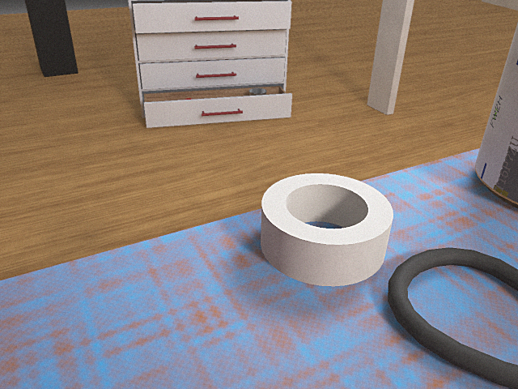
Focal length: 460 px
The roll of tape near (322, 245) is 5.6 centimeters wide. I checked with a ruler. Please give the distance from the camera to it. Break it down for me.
True size ~ 5.6 cm (from the question)
Endpoints: (261, 227), (389, 231)
Apparent size = sqrt((389 - 261)**2 + (231 - 227)**2) = 128 px
Distance from the camera = focal length * true size / apparent size = 460 * 5.6 / 128 = 20.1 cm
